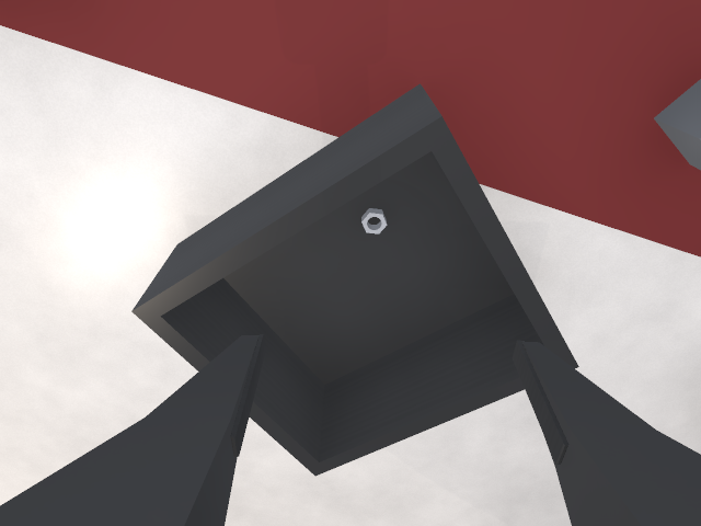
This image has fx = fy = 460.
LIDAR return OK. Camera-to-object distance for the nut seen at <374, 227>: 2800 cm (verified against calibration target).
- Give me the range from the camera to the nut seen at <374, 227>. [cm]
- It looks closer to 20.3 cm, so I'd double-check that 2800 cm.
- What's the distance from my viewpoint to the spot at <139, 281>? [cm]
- Somewhere near 22.8 cm.
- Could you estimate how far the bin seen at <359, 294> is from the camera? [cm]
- I'd estimate 22.5 cm.
